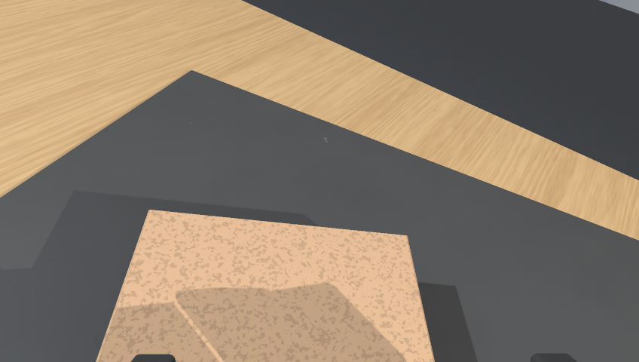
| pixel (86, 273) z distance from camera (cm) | 17.5 |
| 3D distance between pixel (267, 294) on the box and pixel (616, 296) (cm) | 16.3 |
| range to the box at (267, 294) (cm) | 14.8 |
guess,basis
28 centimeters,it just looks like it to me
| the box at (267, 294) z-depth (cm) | 14.8 |
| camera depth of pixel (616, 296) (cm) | 21.2 |
